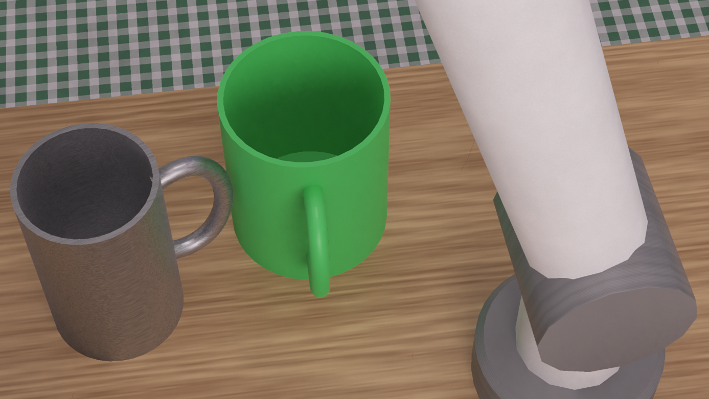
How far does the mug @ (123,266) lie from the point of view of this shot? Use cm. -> 66.5
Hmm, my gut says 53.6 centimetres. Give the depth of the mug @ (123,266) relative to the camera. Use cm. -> 66.5
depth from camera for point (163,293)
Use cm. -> 71
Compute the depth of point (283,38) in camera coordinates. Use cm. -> 72.1
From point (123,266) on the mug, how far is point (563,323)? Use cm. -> 20.9
